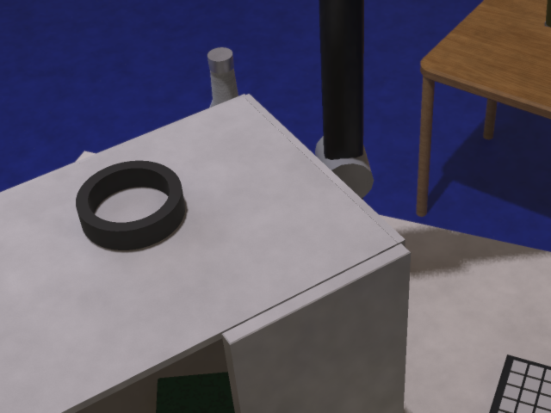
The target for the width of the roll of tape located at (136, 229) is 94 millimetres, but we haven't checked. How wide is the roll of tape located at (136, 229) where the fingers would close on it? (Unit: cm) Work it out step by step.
Depth ≈ 82.3 cm
Edges: (79, 218), (182, 192)
Size in pixels = √((182 − 79)² + (218 − 192)²) = 106 px
Focal length ≈ 900 px
Actual size = depth × size in pixels / focal length = 82.3 × 106 / 900 = 9.7 cm
